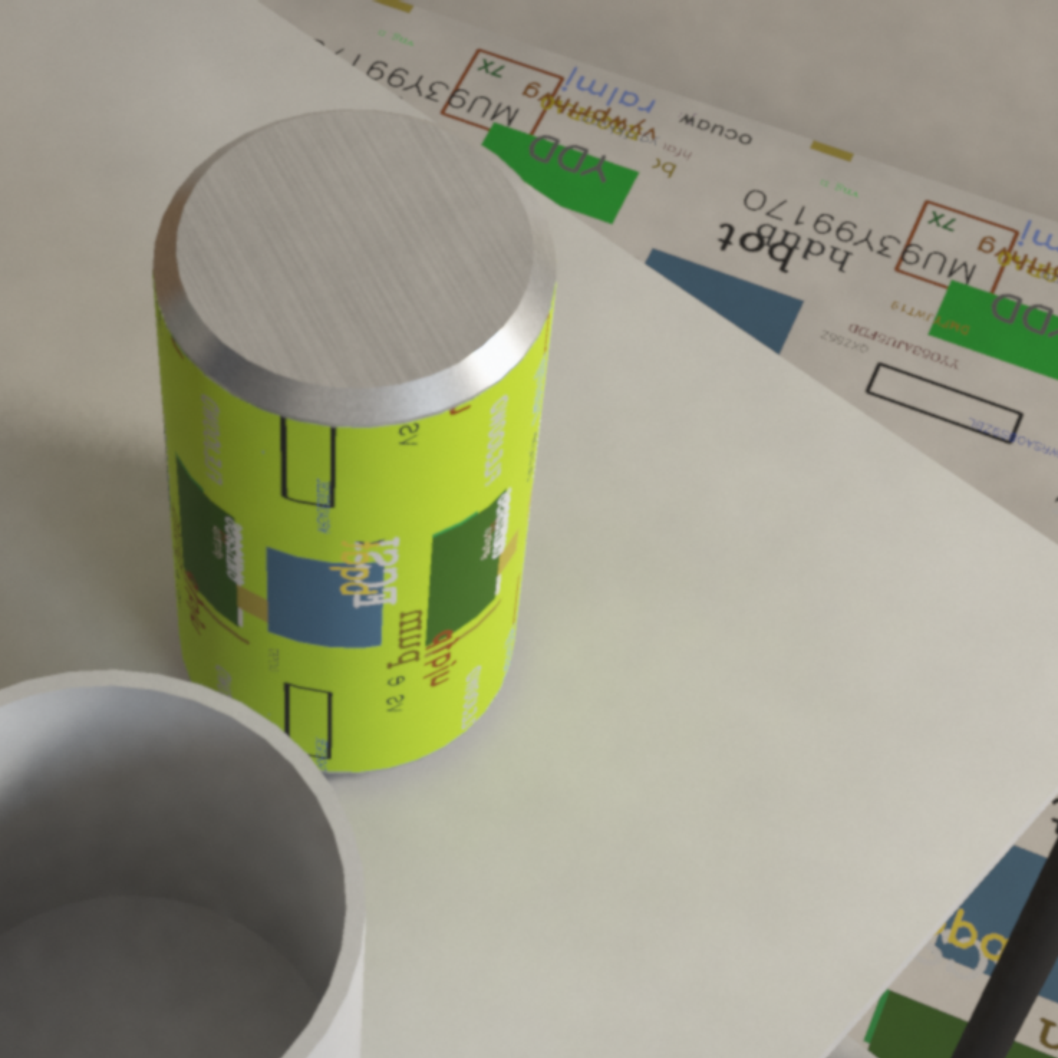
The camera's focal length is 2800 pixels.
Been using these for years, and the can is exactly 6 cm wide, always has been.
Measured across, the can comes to 6 cm.
